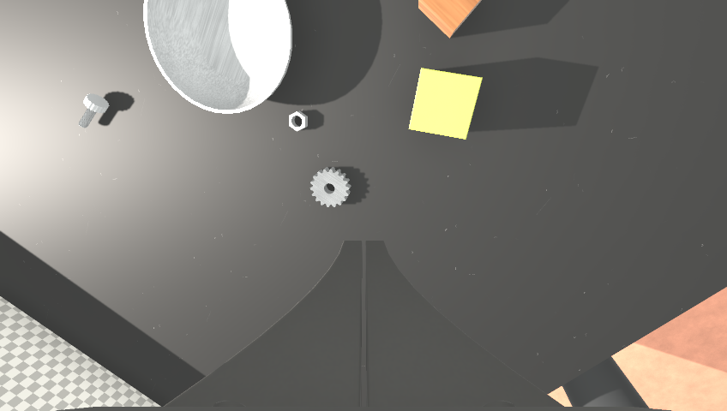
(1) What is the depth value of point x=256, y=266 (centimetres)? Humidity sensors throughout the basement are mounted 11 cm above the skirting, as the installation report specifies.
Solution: roughly 38 cm
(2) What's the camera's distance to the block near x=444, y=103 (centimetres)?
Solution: roughly 24.5 cm
